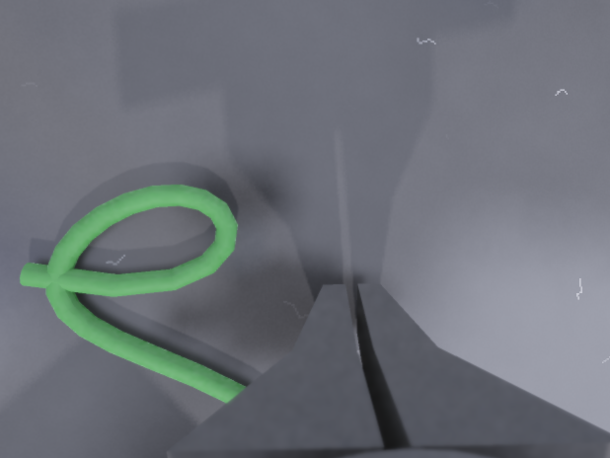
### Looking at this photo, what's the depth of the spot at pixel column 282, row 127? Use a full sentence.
The distance between the lens and the spot at pixel column 282, row 127 is 128 mm.

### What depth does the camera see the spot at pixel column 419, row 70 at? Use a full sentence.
The spot at pixel column 419, row 70 sits 133 mm from the camera.

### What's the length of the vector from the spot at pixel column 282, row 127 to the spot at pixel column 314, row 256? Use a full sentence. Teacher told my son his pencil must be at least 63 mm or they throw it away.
As the crow flies, the spot at pixel column 282, row 127 to the spot at pixel column 314, row 256 is 41 mm.

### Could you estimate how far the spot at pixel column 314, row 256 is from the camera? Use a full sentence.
The distance from the camera to the spot at pixel column 314, row 256 is 132 mm.

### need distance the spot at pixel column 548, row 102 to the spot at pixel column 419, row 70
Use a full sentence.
In the real scene, the spot at pixel column 548, row 102 and the spot at pixel column 419, row 70 are separated by 48 mm, point to point.

